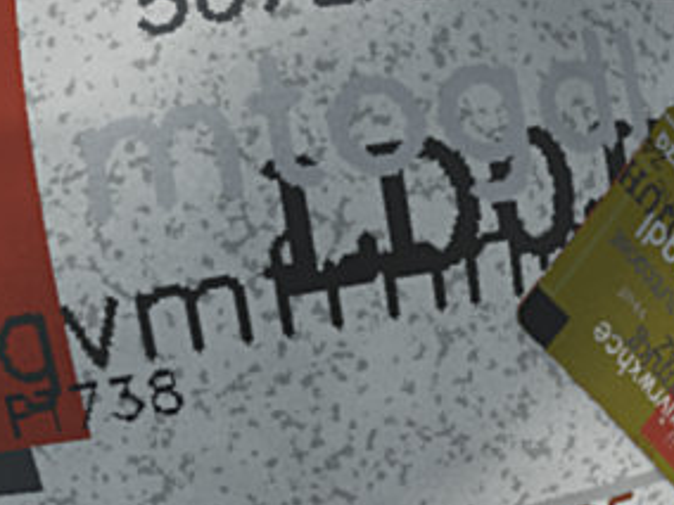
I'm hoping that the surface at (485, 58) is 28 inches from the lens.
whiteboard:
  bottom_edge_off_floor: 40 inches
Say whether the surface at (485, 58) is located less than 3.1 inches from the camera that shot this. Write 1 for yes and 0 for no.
0

